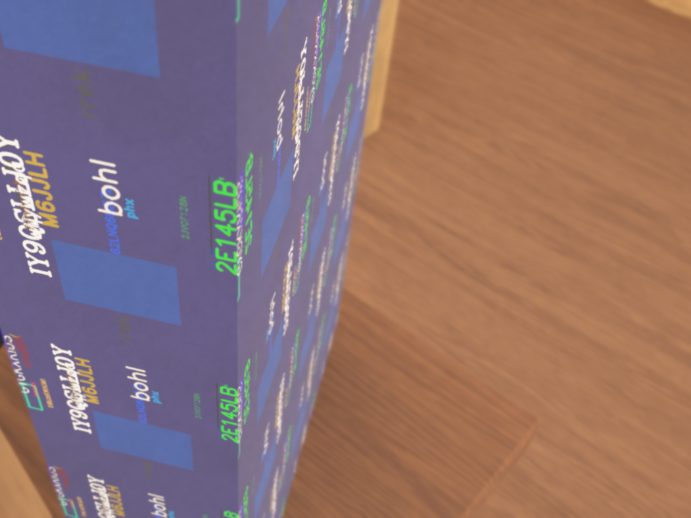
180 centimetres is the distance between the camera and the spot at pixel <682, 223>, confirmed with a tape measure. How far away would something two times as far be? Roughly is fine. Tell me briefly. Going by the figure you gave, it's 360 centimetres.
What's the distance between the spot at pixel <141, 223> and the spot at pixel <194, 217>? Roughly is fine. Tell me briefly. Straight line: 1 centimetre.
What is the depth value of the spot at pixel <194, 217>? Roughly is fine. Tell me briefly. 13 centimetres.
